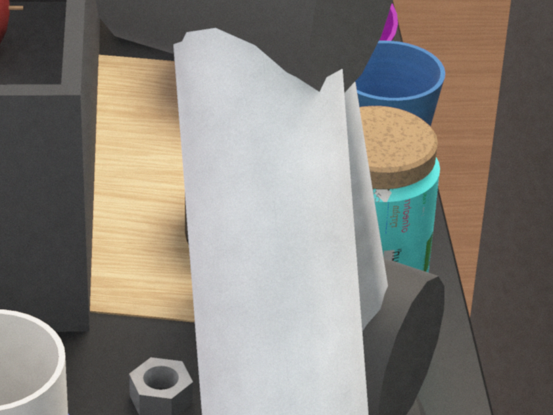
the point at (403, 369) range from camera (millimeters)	908
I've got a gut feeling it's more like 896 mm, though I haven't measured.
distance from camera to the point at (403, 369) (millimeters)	908
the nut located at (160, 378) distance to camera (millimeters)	1030
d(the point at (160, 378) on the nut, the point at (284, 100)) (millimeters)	396
